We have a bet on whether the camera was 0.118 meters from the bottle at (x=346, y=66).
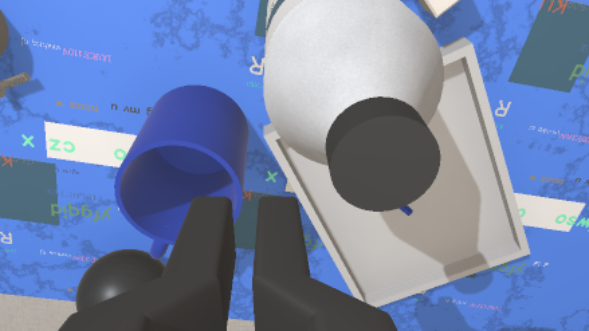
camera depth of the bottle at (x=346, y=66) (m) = 0.146
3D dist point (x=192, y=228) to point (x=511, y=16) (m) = 0.274
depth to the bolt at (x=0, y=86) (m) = 0.298
